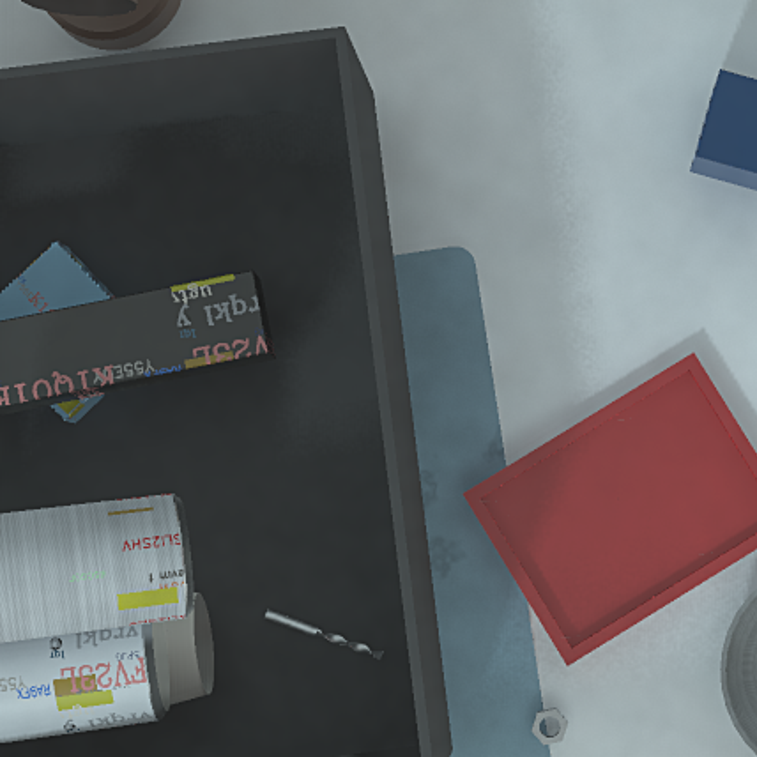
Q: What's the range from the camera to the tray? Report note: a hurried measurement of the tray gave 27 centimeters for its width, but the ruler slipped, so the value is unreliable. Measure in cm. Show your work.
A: Physical span: about 16.1 cm
Edge pixels: (515, 579), (745, 437)
Span in pixels = sqrt((745 - 515)^2 + (579 - 437)^2) = 270 px
Focal length: about 2040 px
Depth = focal length * physical span / span in pixels = 2040 * 16.1 / 270 = 121.6 cm
